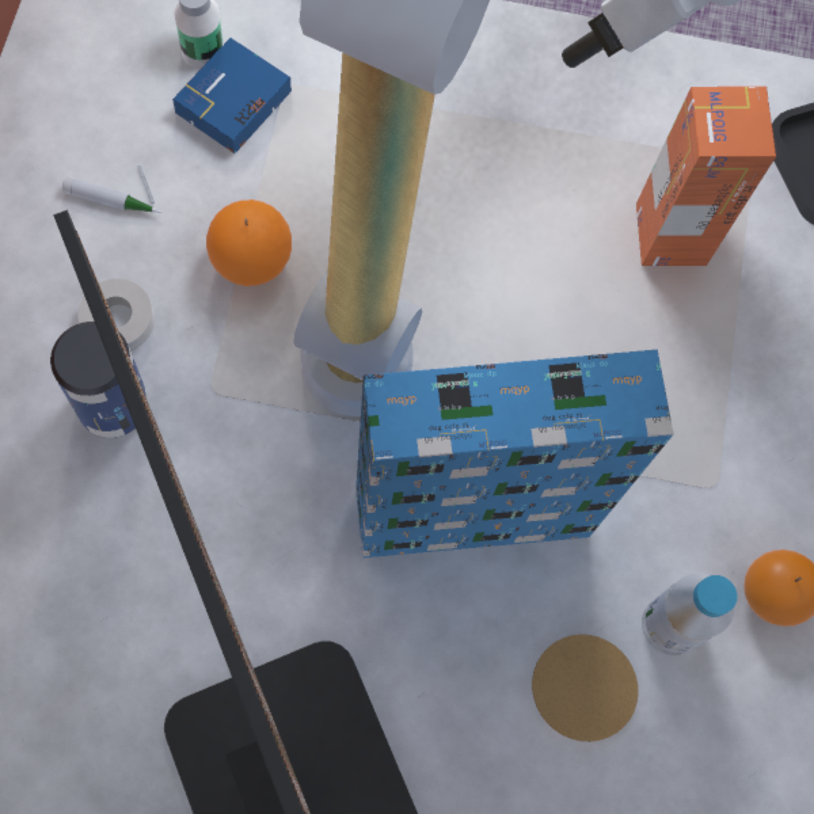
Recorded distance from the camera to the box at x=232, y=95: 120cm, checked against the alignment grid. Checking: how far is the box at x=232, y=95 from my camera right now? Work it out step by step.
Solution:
Depth = 120.0 cm (given)
So the depth is 120.0 cm.
